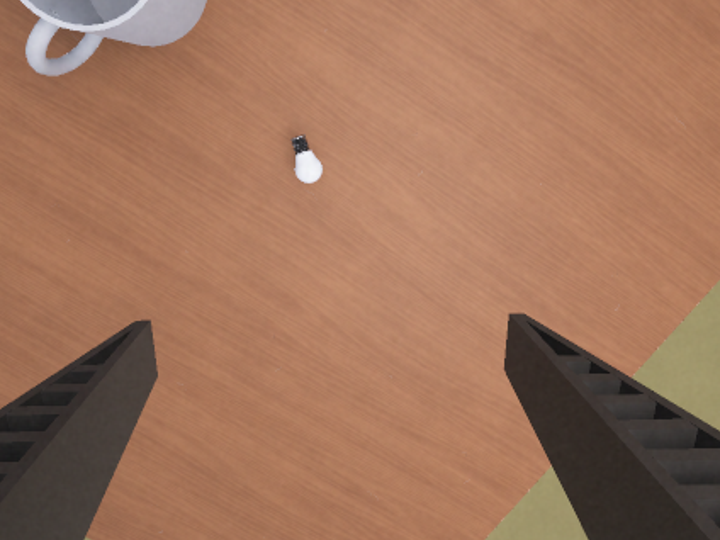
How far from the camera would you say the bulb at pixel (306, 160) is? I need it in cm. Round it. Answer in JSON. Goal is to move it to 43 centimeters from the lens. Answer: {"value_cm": 37}
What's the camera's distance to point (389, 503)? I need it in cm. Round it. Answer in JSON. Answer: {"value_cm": 49}
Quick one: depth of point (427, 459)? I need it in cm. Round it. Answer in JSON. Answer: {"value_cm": 48}
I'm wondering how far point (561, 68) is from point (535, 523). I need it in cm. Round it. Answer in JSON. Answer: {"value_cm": 159}
